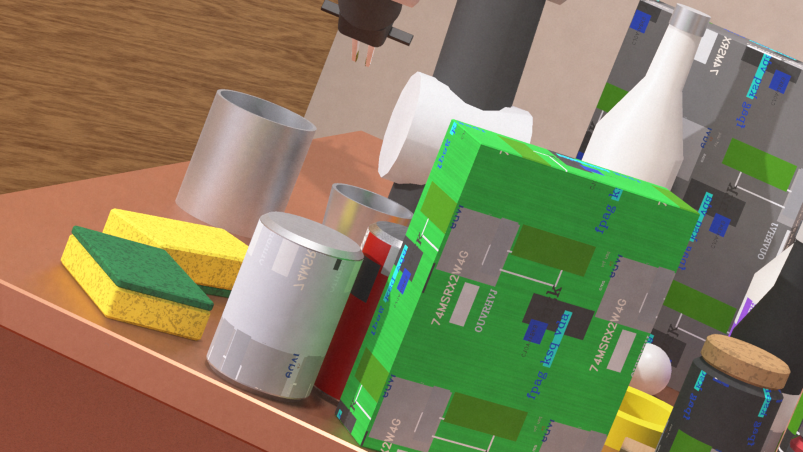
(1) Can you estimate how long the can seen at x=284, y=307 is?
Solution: About 12 cm
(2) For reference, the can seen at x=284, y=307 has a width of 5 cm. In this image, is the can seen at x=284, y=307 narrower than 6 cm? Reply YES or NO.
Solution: YES
